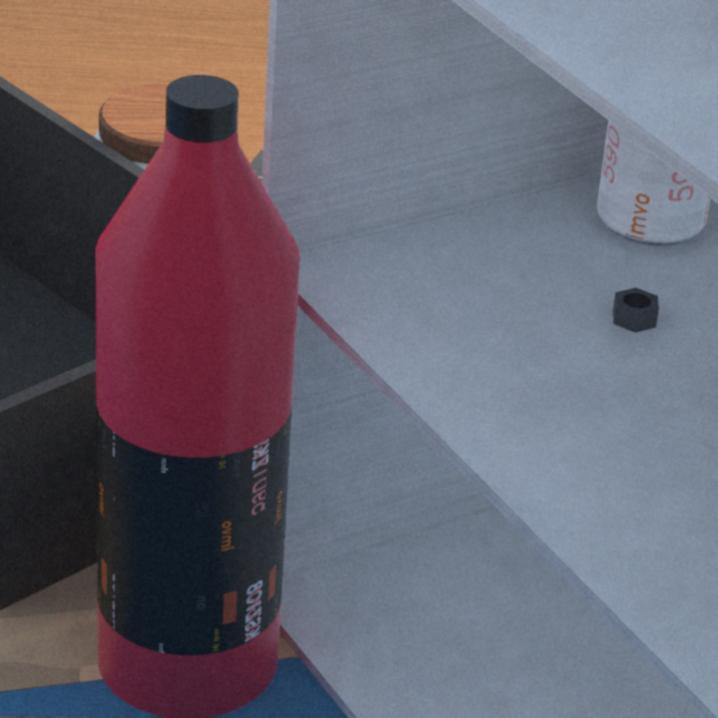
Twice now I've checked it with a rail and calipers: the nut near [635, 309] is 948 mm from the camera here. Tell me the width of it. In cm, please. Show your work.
Distance = 94.8 cm (as stated)
Edges: (613, 306), (657, 313)
Size in the image = √((657 − 613)² + (313 − 306)²) = 45 px
Focal length ≈ 2300 px
Actual size = distance × size in the image ÷ focal length = 94.8 × 45 ÷ 2300 = 1.9 cm
